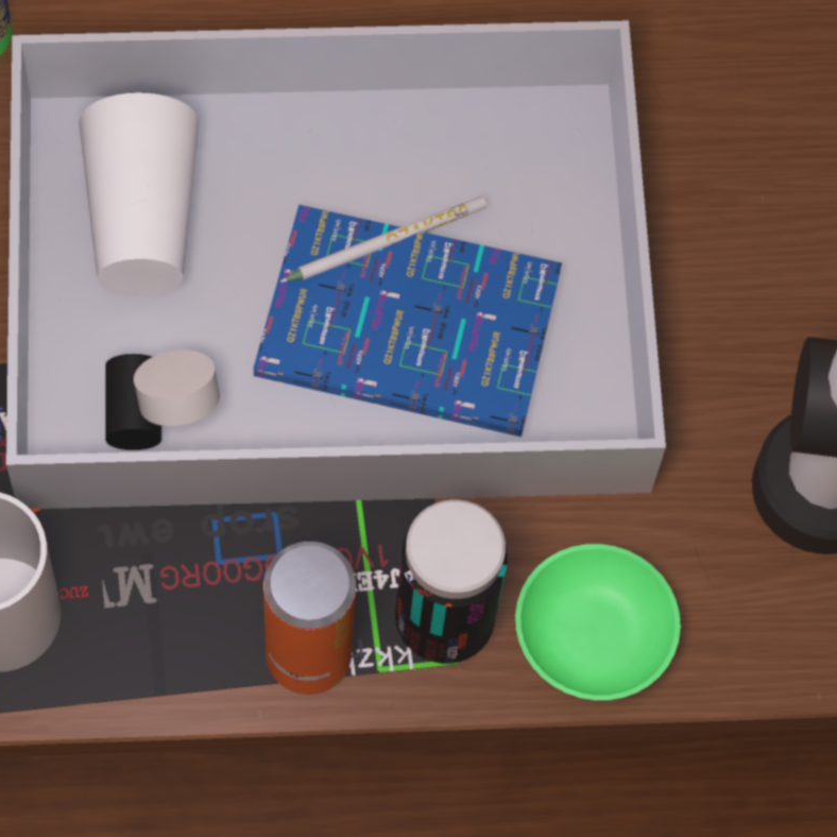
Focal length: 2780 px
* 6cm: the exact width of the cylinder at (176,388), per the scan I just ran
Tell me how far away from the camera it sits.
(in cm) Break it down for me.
Actual span: about 6.0 cm (from the question)
Edge pixels: (138, 395), (216, 380)
Span in the image = sqrt((216 - 138)^2 + (395 - 380)^2) = 79 px
Distance = focal length * actual span / span in the image = 2780 * 6.0 / 79 = 211.1 cm
